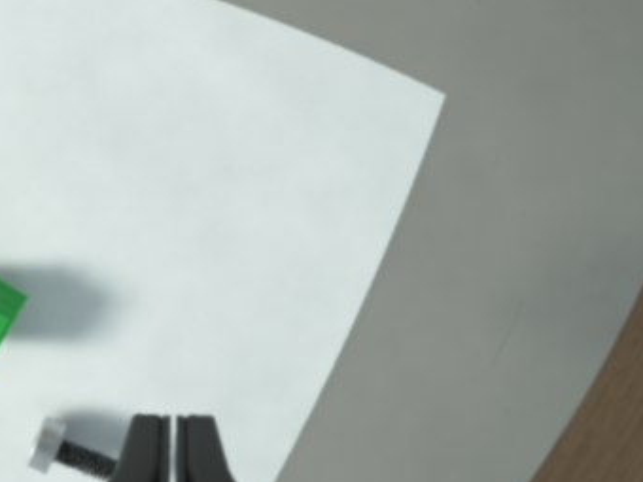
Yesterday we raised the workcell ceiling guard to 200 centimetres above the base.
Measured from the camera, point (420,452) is 25.3 centimetres away.
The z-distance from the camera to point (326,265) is 21.7 centimetres.
